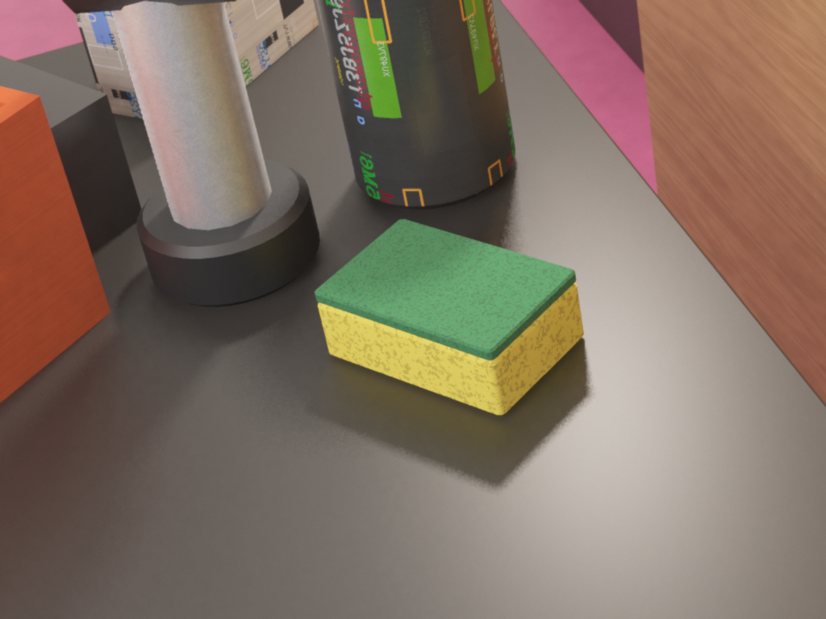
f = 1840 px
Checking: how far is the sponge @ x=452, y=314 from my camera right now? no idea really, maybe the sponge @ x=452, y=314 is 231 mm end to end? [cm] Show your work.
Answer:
Actual size ≈ 10.7 cm
Opposite edges: (338, 270), (564, 353)
Size in the image = √((564 - 338)² + (353 - 270)²) = 241 px
Distance = focal length · actual size / size in the image = 1840 · 10.7 / 241 = 81.7 cm
